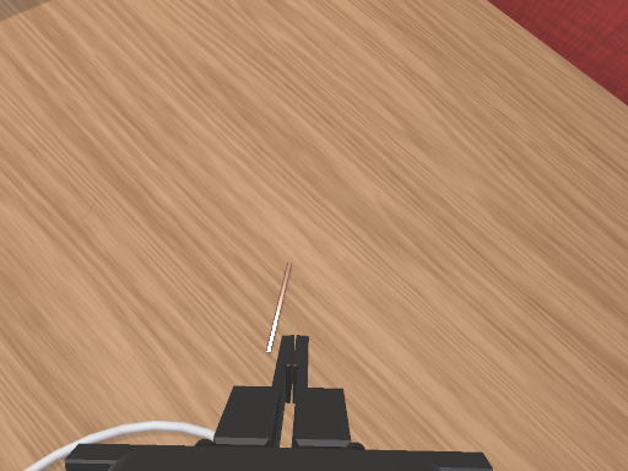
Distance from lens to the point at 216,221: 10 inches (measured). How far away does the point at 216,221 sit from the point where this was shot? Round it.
10 inches
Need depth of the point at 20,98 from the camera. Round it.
~10 inches
